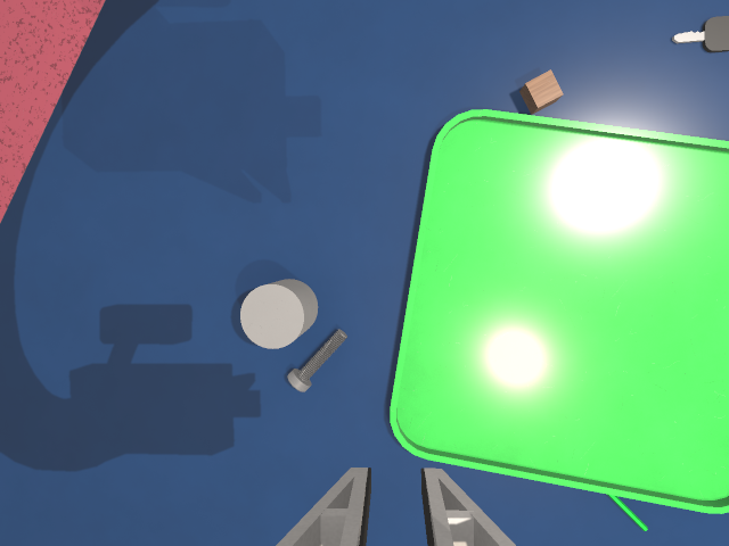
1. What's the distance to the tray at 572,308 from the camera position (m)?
0.381
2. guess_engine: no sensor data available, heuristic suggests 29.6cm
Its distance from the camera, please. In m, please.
0.381
